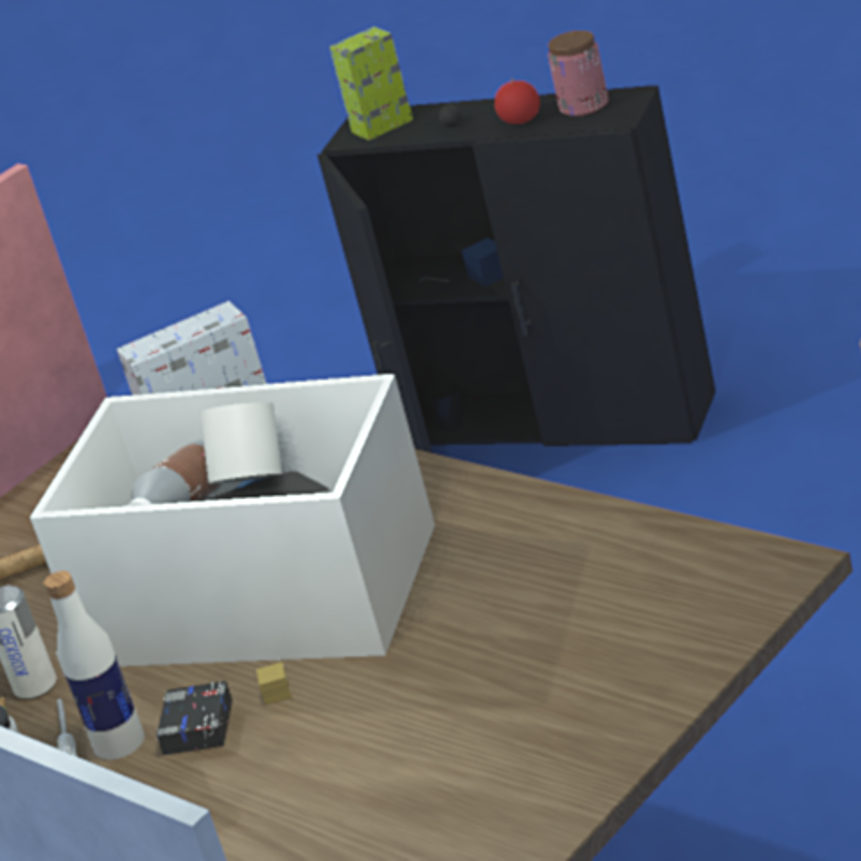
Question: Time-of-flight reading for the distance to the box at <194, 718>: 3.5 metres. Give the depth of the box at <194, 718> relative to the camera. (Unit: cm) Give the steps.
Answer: Distance = 350.0 cm, as given
No estimate is needed, so the answer is 350.0 cm.
